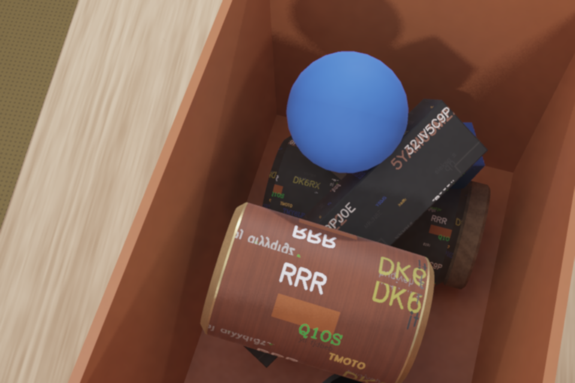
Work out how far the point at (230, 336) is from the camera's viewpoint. 42.6cm
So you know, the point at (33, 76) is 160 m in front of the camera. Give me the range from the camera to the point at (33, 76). That 160 m doesn't fit this picture. I'd estimate 157.1cm.
